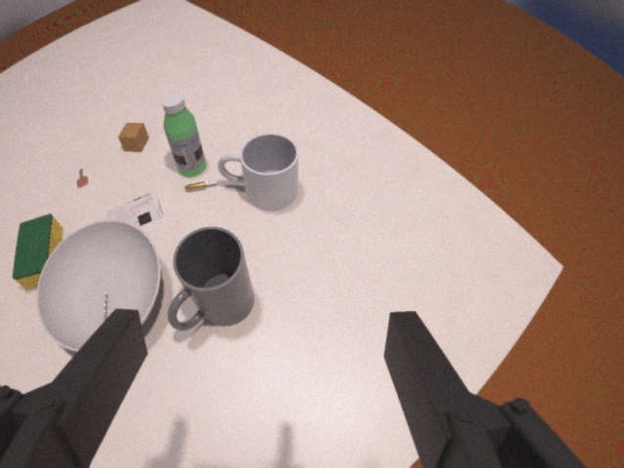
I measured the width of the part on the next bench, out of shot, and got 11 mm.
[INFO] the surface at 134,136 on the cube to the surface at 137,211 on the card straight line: 134 mm.
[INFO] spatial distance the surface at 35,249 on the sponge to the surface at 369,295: 466 mm.
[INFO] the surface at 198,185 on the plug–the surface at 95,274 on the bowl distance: 199 mm.
